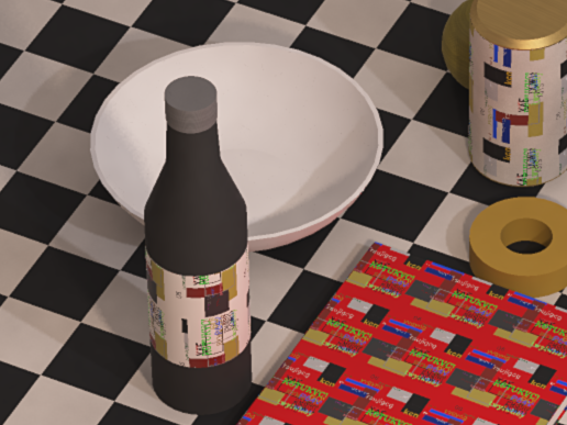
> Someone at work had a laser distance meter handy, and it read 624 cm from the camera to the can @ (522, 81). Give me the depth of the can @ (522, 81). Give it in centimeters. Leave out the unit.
624
